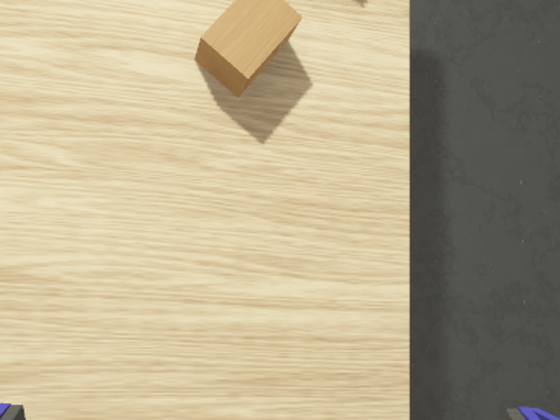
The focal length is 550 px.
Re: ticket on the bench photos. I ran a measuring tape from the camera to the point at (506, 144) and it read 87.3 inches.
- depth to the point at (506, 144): 87.3 inches
